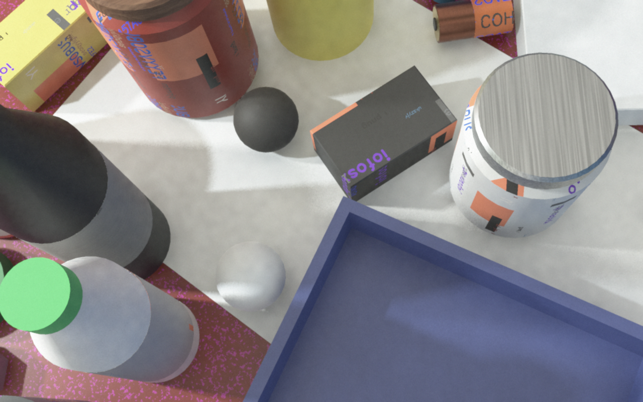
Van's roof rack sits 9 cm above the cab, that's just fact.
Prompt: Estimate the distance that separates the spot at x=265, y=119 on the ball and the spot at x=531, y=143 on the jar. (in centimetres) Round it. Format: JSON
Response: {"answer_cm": 17}

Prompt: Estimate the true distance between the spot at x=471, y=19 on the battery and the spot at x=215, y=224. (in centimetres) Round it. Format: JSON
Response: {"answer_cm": 22}

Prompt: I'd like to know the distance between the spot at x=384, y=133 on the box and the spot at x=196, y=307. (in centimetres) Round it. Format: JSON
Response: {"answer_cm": 16}

